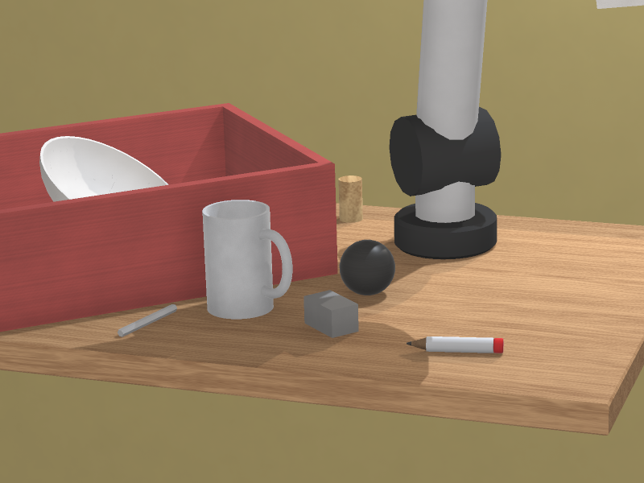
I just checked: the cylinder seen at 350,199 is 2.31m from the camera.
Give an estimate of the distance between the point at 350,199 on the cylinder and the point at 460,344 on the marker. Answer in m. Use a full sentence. A straight line from the point at 350,199 on the cylinder to the point at 460,344 on the marker would be 0.45m long.
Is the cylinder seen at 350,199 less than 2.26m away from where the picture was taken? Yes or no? No.
